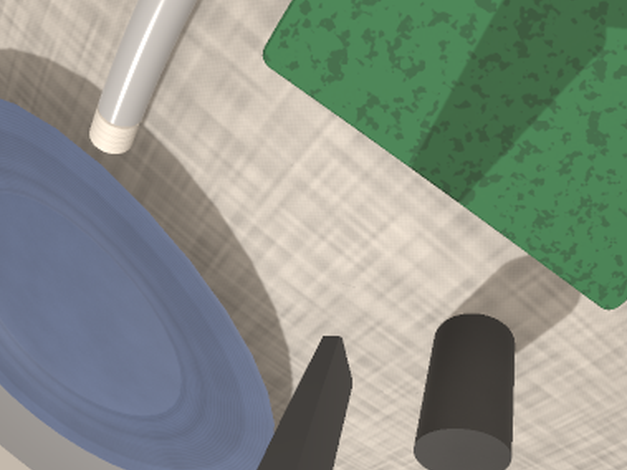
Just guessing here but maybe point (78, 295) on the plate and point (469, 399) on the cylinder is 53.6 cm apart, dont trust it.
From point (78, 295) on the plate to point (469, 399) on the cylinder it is 19.6 cm.
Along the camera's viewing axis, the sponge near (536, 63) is 9.1 cm out.
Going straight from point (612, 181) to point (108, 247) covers 19.3 cm.
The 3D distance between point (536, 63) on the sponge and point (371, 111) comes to 3.6 cm.
